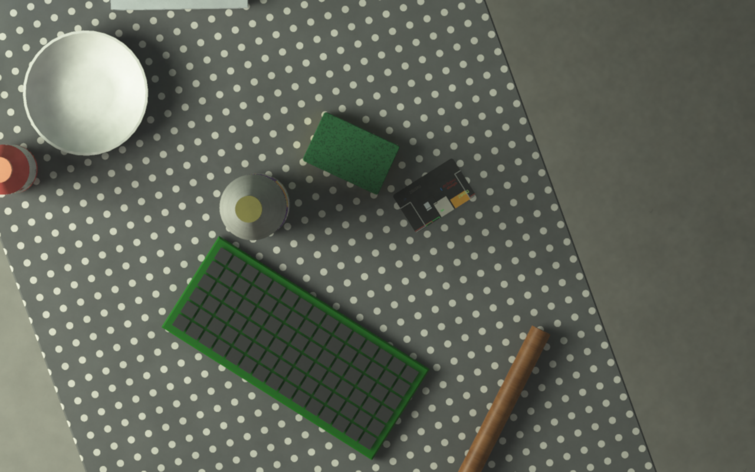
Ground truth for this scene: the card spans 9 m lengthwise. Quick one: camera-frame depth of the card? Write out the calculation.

9 m can't be right, so I'll go by the picture.
True span ≈ 8.6 cm
Opposite edges: (404, 214), (463, 176)
Apparent span = √((463 - 404)² + (214 - 176)²) = 70 px
Focal length ≈ 3200 px
Distance from the camera = focal length · true span / apparent span = 3200 · 8.6 / 70 = 393.1 cm
